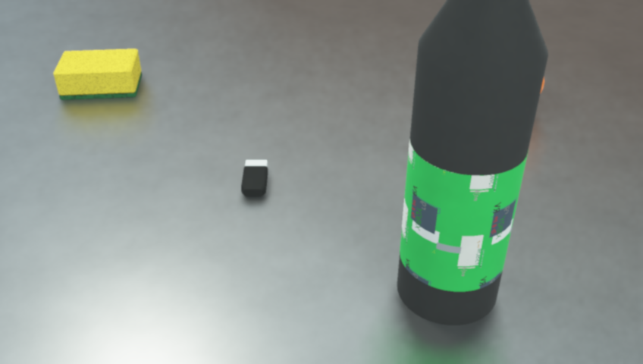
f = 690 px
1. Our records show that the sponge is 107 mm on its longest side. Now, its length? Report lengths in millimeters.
107 mm
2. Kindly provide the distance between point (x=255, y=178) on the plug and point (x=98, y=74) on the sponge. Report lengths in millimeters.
approx. 284 mm
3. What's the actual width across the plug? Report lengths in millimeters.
approx. 25 mm
